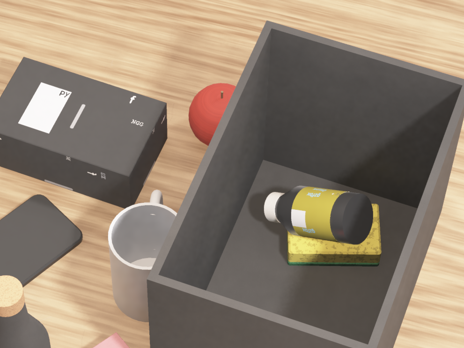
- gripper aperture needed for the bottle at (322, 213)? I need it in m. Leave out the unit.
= 0.05
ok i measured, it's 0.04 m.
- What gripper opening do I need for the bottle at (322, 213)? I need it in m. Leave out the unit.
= 0.04
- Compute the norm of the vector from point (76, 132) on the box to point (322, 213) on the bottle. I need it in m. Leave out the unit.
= 0.22
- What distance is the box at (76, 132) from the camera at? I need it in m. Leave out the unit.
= 1.3
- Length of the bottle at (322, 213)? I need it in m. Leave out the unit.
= 0.09
